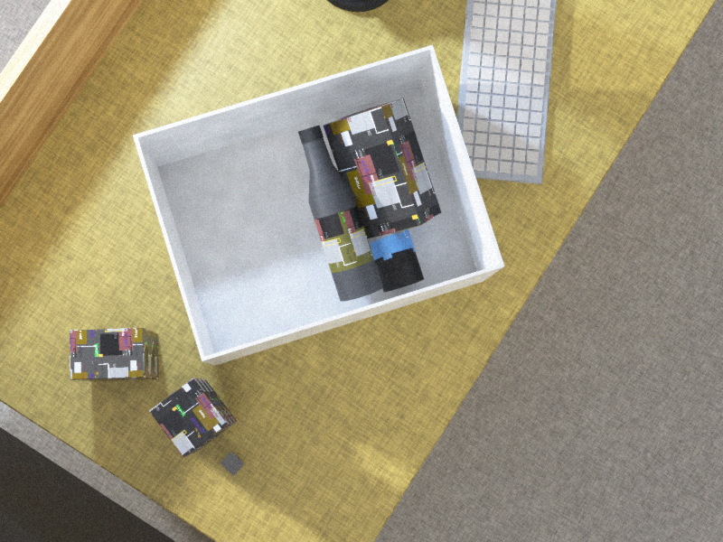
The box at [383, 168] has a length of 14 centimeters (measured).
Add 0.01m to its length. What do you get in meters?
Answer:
0.15m.
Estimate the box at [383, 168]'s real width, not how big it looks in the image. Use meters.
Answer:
0.09m.
